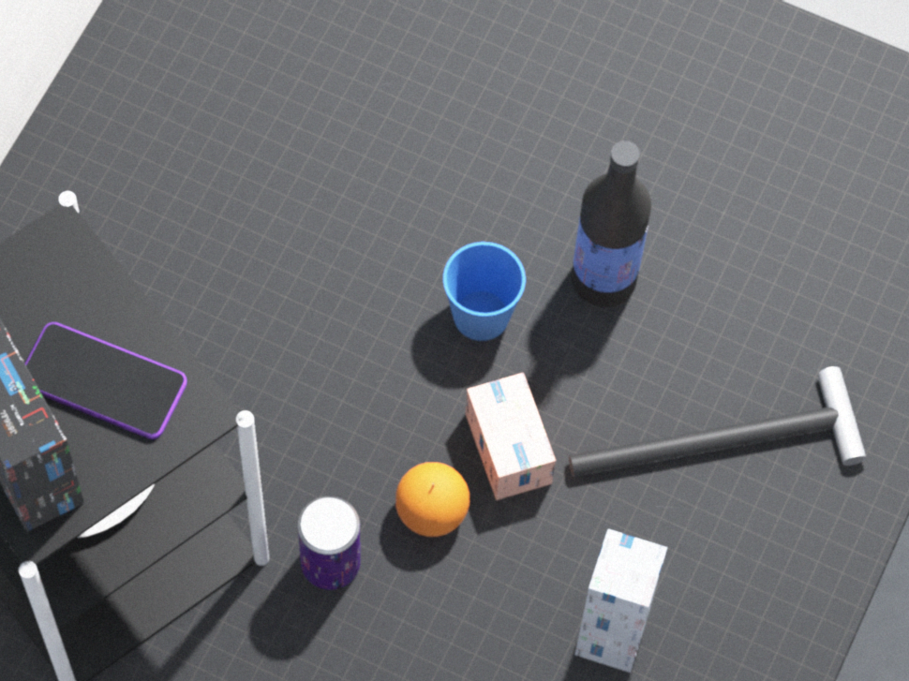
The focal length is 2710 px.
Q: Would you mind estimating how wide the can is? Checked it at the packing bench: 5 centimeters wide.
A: 5 centimeters
